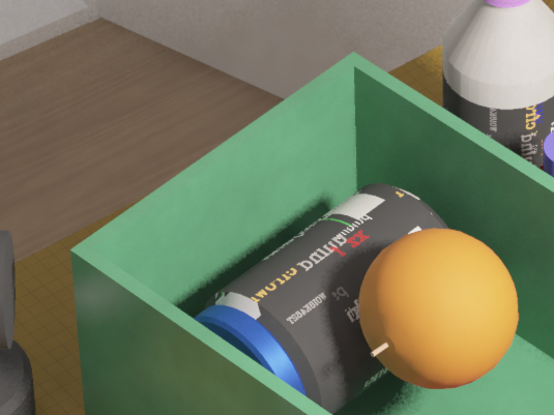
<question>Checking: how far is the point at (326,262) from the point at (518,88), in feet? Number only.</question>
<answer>0.5</answer>
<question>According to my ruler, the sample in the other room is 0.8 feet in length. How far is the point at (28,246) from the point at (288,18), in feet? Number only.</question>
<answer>0.9</answer>
